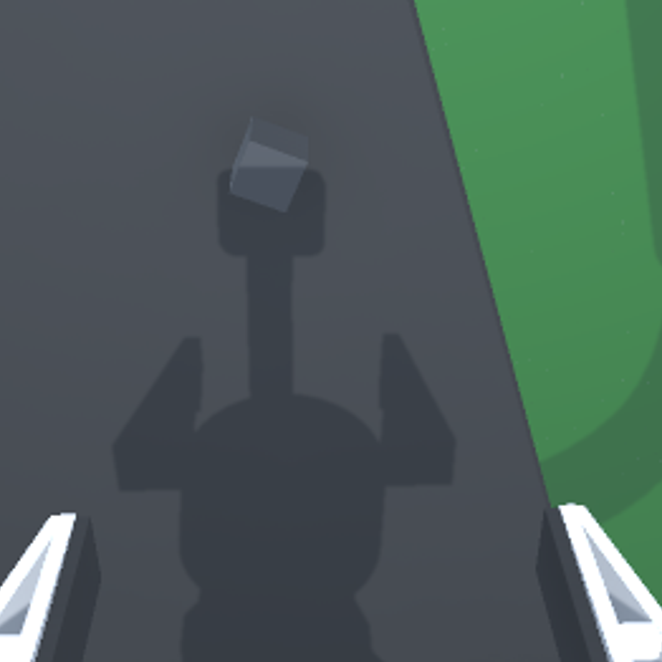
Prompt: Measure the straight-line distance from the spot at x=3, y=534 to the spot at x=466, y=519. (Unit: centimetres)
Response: 21.3 cm

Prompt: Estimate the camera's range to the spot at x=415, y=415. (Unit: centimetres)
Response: 41.2 cm

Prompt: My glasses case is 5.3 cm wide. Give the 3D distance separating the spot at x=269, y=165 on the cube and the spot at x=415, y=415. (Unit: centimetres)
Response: 14.1 cm

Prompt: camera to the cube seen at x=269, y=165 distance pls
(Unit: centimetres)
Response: 32.1 cm

